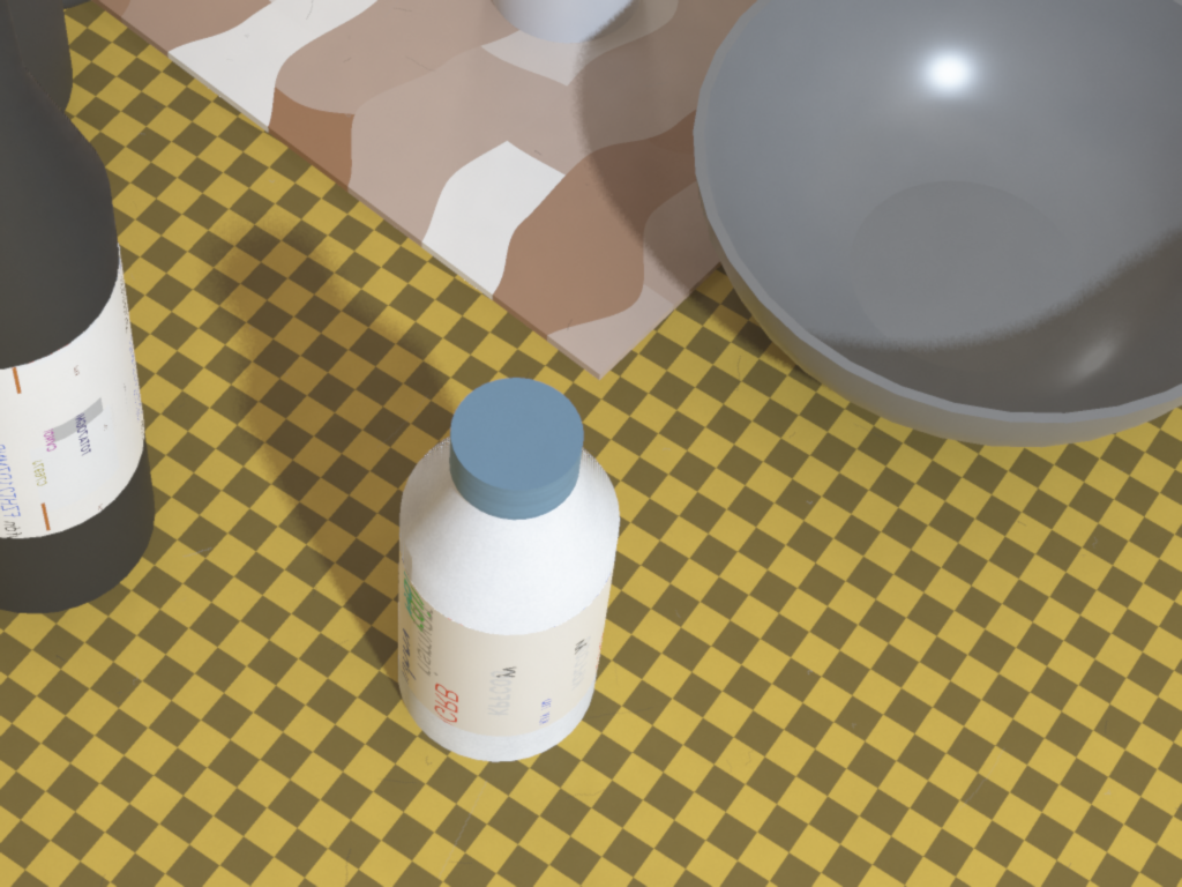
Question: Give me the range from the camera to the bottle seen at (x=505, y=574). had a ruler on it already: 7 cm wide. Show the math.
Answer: True size = 7.0 cm (your figure)
Edge pixels: (399, 564), (610, 574)
Size in the image = √((610 − 399)² + (574 − 564)²) = 211 px
Focal length ≈ 2590 px
Distance from the camera = focal length × true size / size in the image = 2590 × 7.0 / 211 = 85.9 cm
